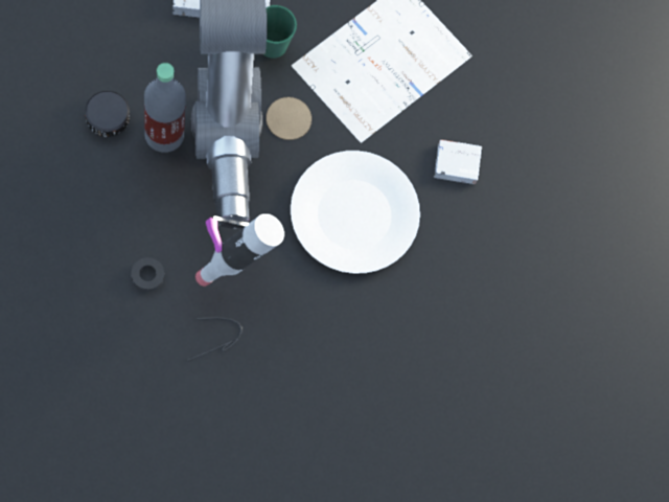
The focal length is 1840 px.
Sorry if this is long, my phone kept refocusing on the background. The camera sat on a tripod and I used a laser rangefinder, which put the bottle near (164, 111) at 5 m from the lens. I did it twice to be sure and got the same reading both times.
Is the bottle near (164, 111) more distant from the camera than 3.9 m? Yes
